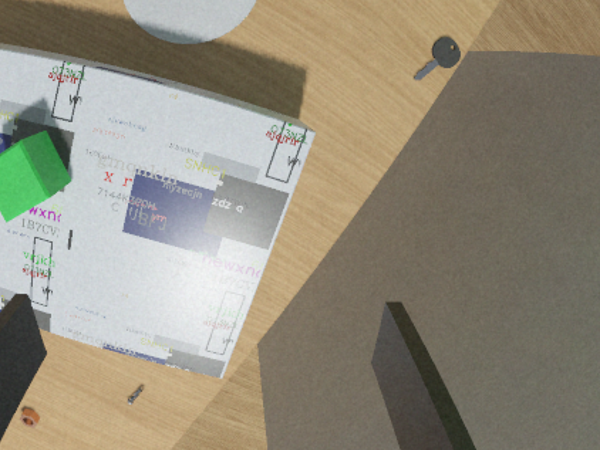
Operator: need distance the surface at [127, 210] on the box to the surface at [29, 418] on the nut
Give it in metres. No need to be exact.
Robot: Approx. 0.3 m.
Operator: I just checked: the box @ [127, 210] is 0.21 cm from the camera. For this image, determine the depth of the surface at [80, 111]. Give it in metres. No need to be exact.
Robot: Approx. 0.19 m.
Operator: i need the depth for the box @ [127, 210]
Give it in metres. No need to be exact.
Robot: I think there's been a mix-up: it looks like 0.21 m, not 0.21 cm.
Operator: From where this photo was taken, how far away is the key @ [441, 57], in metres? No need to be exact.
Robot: Approx. 0.27 m.
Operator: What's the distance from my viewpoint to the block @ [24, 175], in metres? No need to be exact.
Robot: Approx. 0.17 m.
